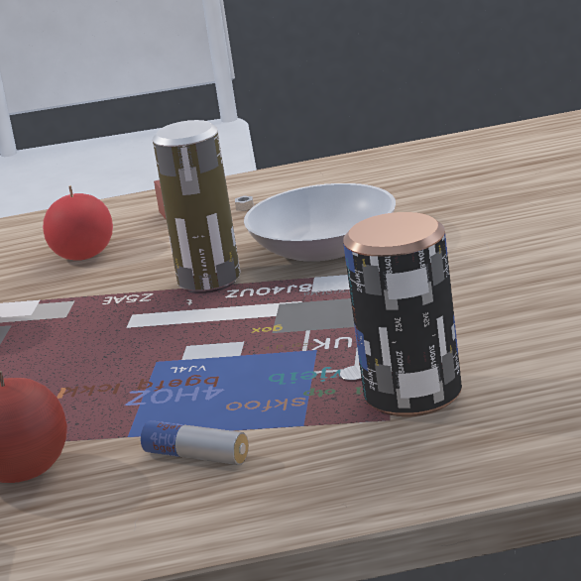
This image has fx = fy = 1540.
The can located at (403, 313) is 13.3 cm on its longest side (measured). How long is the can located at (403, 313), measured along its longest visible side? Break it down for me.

Real size = 13.3 cm (your figure)
No estimate is needed, so the answer is 13.3 cm.
